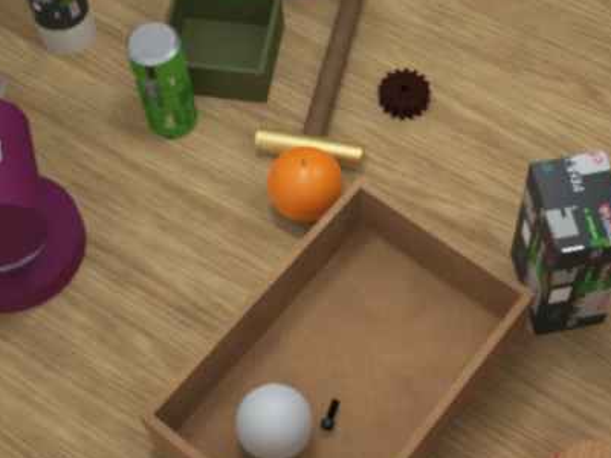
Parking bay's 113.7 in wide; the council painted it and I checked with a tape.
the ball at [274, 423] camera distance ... 37.8 in
